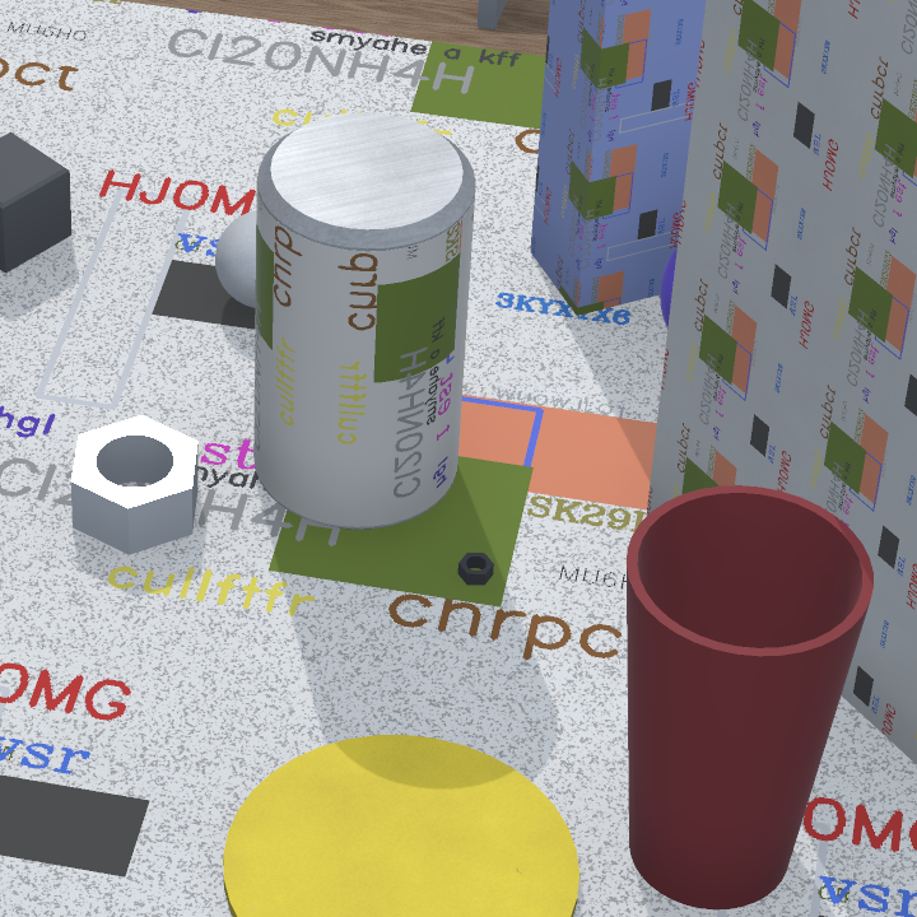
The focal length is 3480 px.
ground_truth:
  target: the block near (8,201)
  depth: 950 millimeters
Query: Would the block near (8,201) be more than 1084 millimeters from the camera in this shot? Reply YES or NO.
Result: NO
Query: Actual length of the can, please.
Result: 106 millimeters
